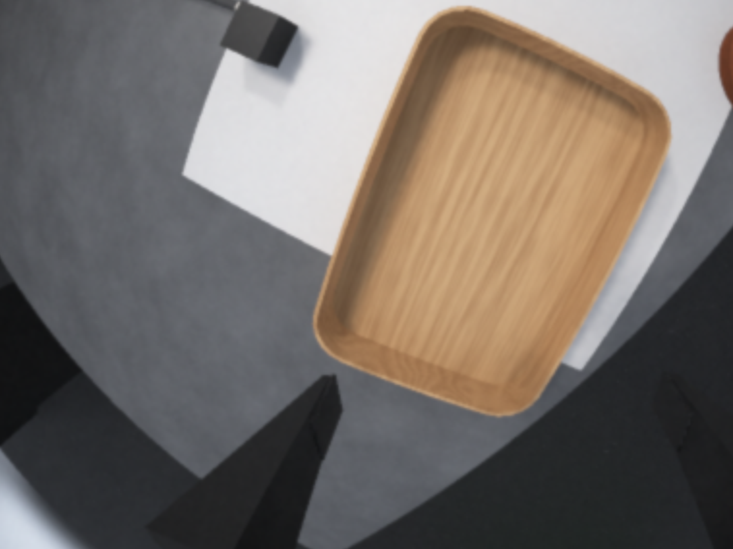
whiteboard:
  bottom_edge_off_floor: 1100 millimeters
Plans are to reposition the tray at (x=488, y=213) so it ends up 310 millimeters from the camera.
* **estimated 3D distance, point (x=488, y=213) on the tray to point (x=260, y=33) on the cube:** 206 millimeters
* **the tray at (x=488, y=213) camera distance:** 280 millimeters
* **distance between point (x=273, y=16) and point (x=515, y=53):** 168 millimeters
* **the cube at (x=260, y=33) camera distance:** 241 millimeters
